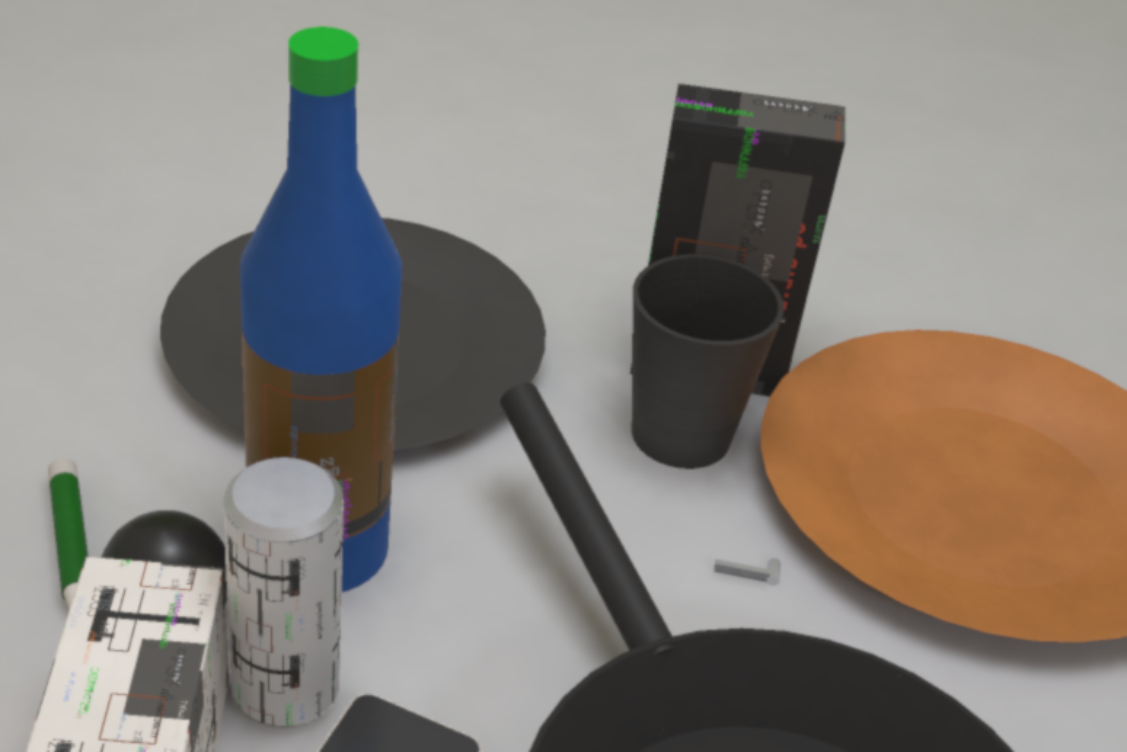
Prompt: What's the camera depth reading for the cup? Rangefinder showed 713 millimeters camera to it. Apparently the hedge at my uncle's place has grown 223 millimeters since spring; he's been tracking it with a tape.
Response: 713 millimeters

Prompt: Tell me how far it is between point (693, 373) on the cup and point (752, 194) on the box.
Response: about 88 millimeters

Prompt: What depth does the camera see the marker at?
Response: about 697 millimeters

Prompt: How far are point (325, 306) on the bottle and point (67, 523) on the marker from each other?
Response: about 179 millimeters

